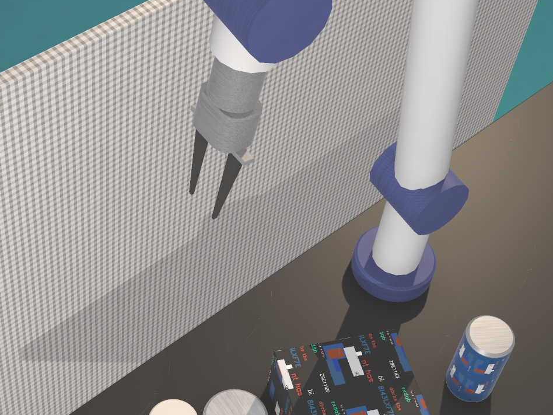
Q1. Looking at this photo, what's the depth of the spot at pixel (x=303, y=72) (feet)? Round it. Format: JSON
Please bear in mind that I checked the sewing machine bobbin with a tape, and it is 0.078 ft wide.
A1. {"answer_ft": 6}

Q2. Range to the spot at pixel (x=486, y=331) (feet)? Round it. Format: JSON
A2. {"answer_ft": 5}

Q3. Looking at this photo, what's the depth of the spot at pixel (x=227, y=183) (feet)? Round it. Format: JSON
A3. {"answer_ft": 4}

